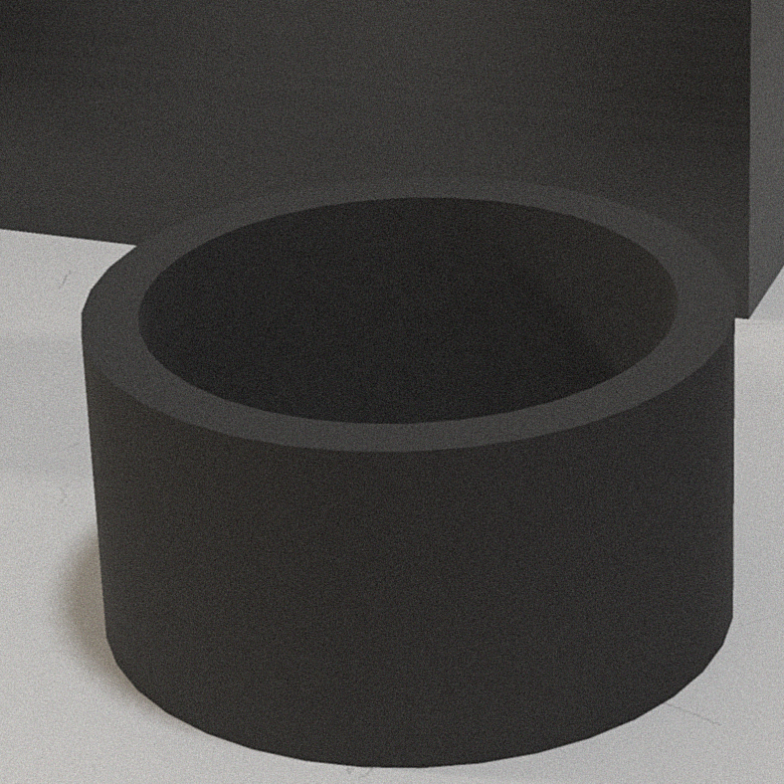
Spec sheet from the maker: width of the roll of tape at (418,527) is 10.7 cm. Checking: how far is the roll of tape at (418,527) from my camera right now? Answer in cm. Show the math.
True size = 10.7 cm (given)
Edge pixels: (93, 472), (733, 472)
Size in the image = 733 - 93 = 640 px
Focal length: about 3570 px
Distance = focal length * true size / size in the image = 3570 * 10.7 / 640 = 59.7 cm
